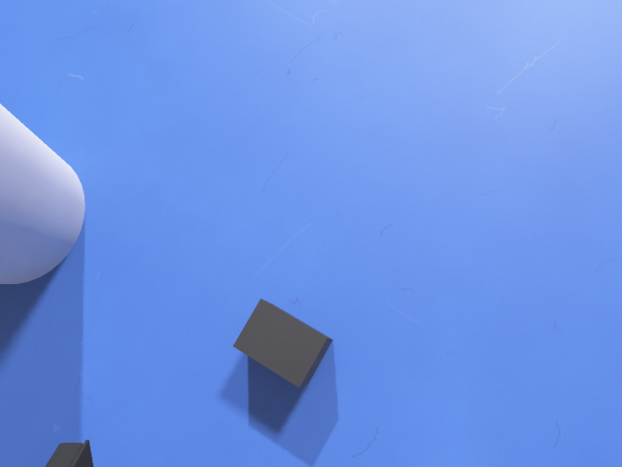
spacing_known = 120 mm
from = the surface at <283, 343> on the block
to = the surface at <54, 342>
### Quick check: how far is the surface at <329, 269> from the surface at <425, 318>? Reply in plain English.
Straight line: 48 mm.

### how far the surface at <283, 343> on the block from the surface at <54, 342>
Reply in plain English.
Using the given value, 120 mm.

